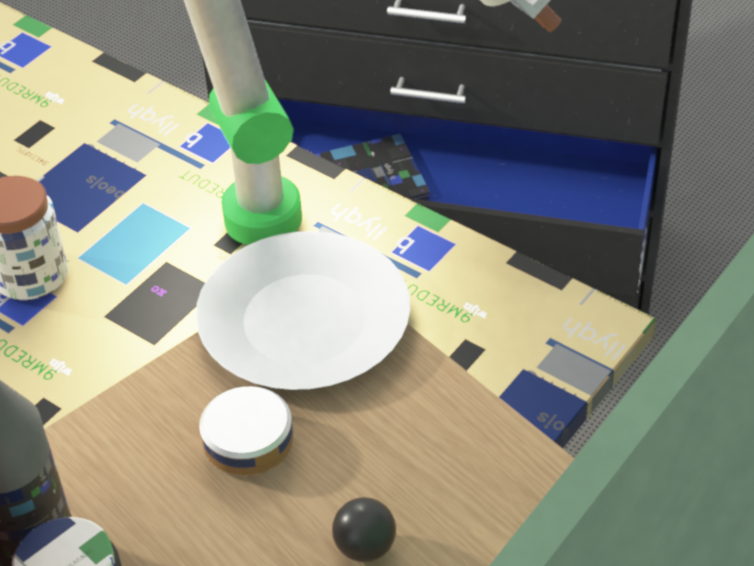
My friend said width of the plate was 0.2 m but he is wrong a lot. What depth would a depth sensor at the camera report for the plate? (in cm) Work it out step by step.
True size ≈ 21.3 cm
Opposite edges: (196, 310), (409, 310)
Size in pixels = 409 − 196 = 213 px
Focal length ≈ 1580 px
Depth = focal length × true size / size in pixels = 1580 × 21.3 / 213 = 158.0 cm
